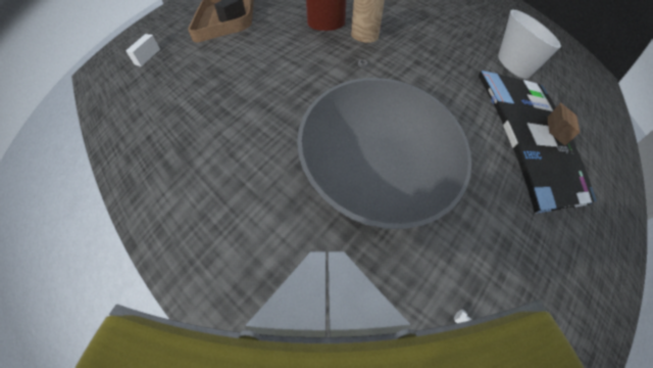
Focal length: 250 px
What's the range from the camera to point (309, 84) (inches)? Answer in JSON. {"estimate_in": 9.9}
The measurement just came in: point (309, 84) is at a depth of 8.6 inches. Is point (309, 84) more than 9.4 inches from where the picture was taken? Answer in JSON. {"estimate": false}
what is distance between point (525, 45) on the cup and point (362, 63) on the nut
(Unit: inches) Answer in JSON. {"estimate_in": 8.2}
